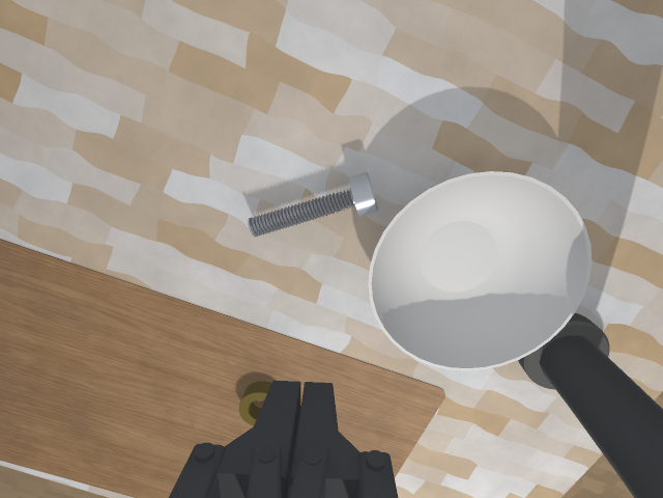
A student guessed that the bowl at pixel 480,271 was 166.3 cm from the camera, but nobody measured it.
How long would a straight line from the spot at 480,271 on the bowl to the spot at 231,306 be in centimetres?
27.1

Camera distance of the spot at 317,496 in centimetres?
7.9

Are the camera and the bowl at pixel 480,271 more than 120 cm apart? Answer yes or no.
No.

